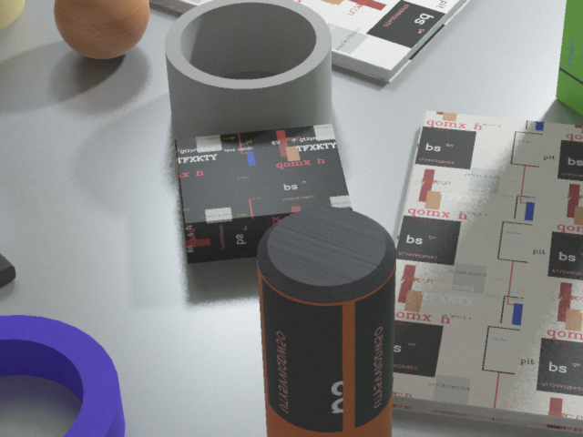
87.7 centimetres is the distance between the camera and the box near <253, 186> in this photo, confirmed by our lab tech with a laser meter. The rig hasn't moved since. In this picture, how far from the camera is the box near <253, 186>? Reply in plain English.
Depth: 87.7 centimetres.
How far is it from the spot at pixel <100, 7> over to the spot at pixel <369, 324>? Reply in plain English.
I get 42.2 centimetres.
